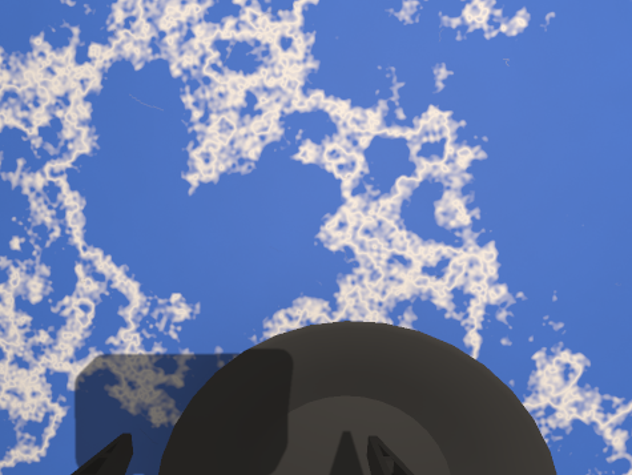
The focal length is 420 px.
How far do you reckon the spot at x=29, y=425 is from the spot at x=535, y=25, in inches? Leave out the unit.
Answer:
11
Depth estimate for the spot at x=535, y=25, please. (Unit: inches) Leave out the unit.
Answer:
7.6
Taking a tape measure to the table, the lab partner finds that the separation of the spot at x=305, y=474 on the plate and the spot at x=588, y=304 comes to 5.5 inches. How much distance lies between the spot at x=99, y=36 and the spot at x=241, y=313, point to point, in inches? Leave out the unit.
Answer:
5.3
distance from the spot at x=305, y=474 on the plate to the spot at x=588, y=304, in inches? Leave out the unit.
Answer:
5.5
